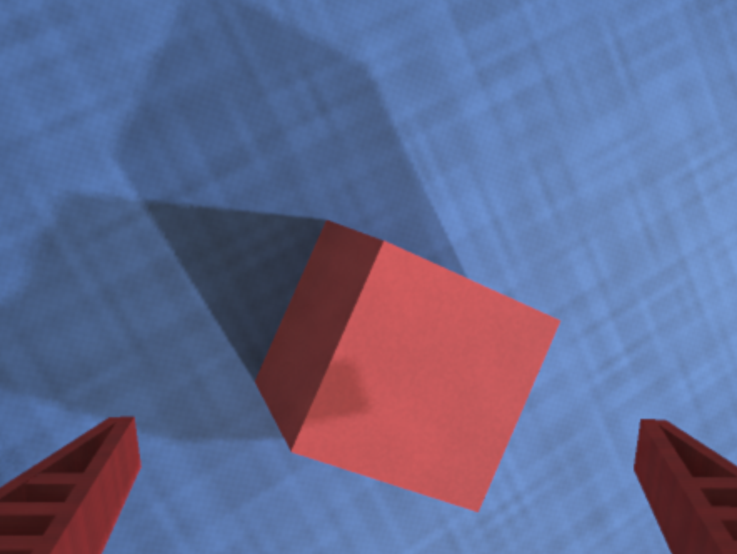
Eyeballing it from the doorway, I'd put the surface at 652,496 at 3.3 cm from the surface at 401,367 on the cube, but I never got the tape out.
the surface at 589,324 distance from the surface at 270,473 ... 8.2 cm
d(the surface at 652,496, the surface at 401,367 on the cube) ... 4.2 cm
